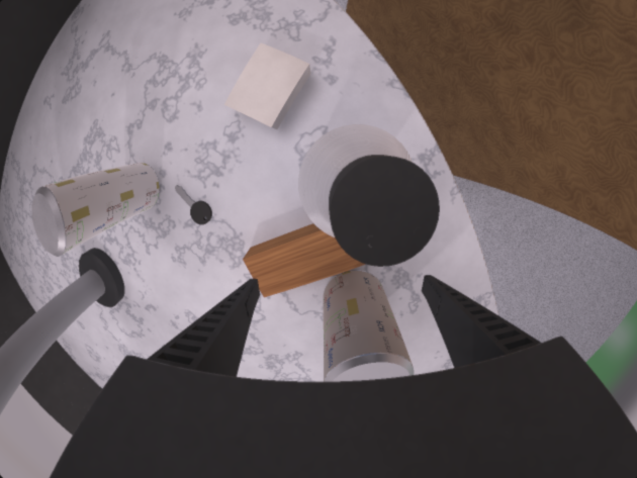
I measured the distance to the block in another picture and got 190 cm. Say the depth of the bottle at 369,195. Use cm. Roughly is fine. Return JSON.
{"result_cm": 6}
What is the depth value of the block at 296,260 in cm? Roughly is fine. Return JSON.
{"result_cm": 22}
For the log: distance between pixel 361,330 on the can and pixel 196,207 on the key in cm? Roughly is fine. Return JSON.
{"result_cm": 19}
